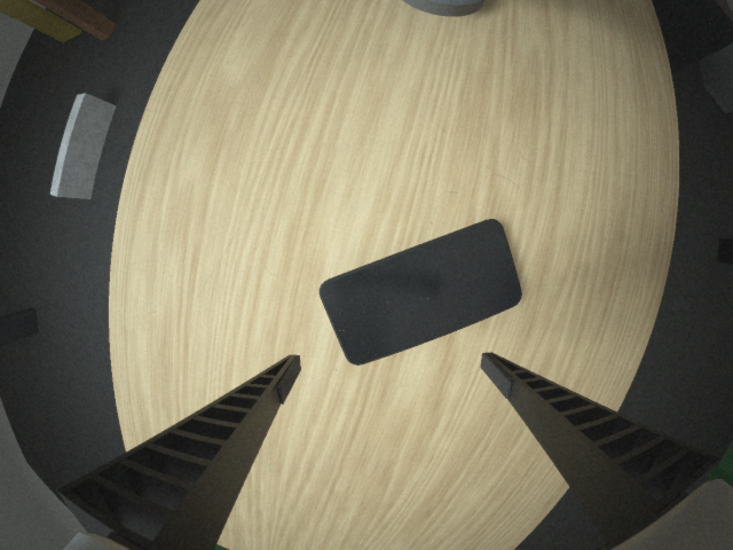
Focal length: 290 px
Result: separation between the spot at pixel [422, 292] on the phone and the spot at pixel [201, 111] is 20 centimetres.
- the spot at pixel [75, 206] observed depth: 78 centimetres.
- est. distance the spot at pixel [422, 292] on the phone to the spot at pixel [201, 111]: 20 centimetres.
